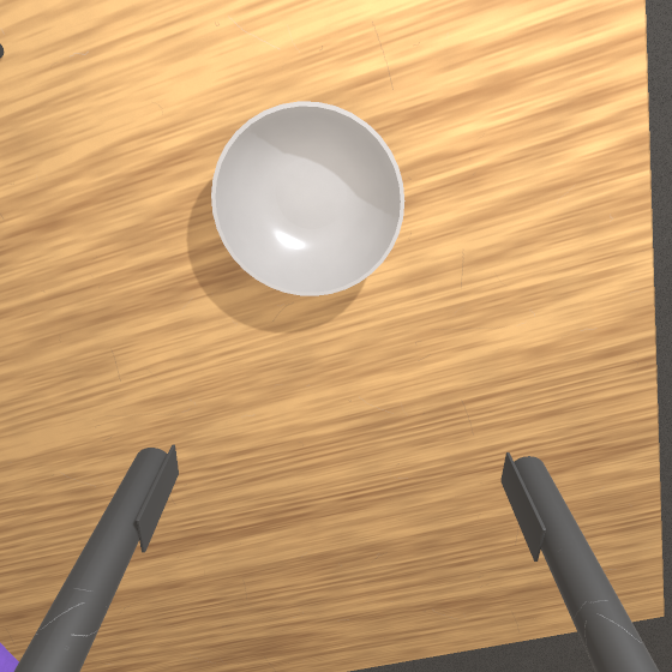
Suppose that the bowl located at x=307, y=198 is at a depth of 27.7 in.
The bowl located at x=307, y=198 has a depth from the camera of 27.7 in.
